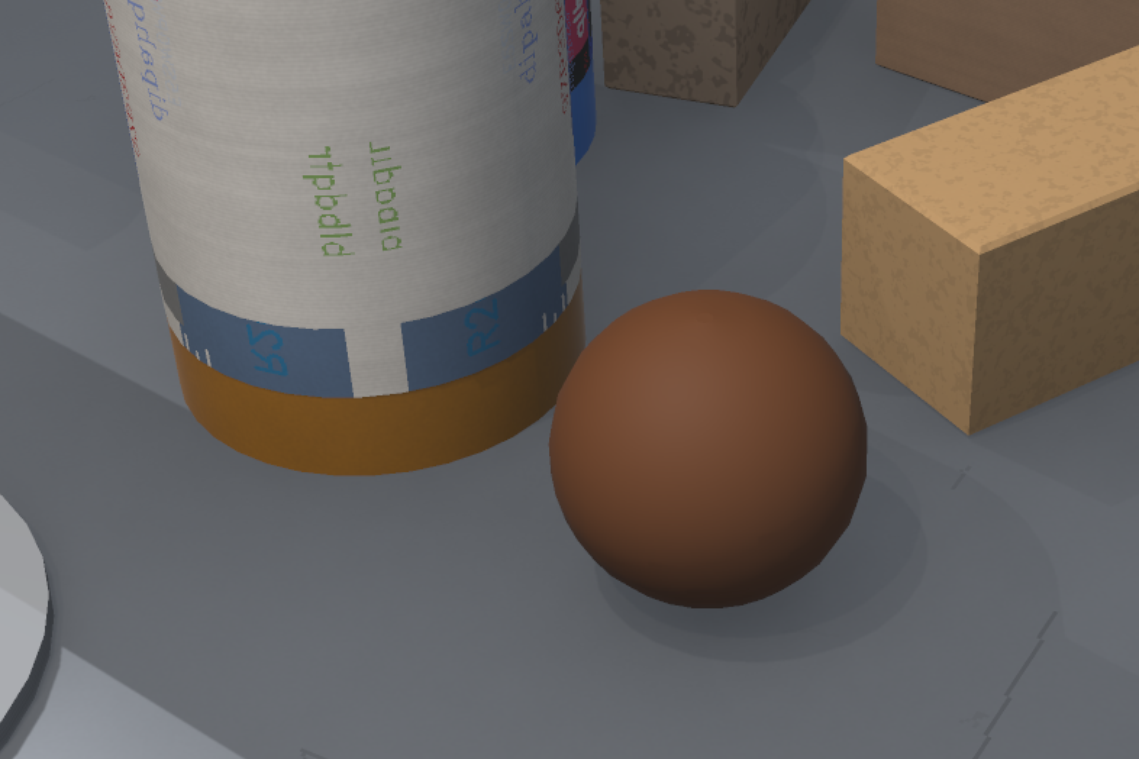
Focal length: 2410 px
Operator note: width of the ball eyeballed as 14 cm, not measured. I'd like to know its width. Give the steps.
Depth: about 32.3 cm
Edges: (549, 449), (865, 449)
Size in pixels = 865 - 549 = 316 px
Actual size = depth * size in pixels / focal length = 32.3 * 316 / 2410 = 4.2 cm
